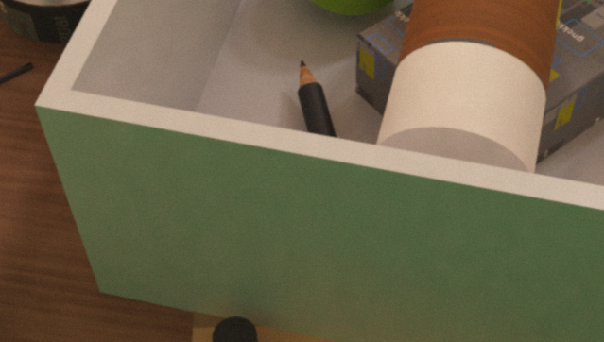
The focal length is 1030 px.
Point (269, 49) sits 20 in from the camera.
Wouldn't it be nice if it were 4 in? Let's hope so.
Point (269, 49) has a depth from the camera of 20 in.
